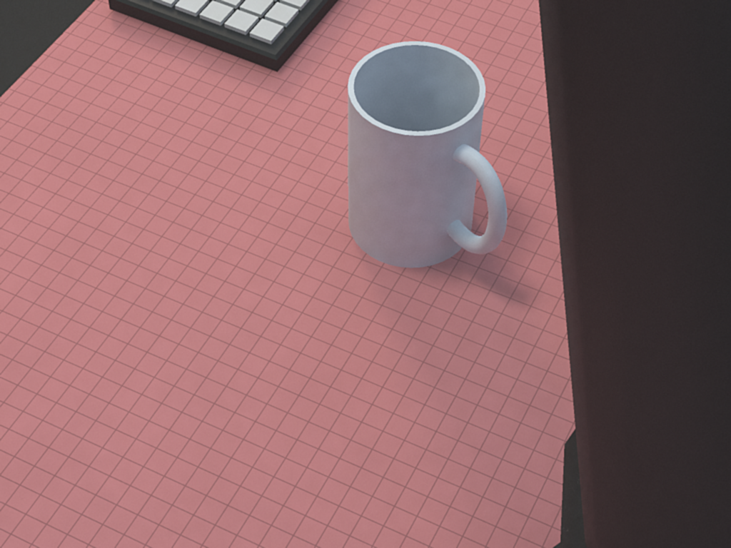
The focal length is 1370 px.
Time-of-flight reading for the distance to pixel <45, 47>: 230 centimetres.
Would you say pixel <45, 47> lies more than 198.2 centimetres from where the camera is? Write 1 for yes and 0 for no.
1
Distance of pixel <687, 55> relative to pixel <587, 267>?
11.7 centimetres
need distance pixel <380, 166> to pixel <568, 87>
51.4 centimetres
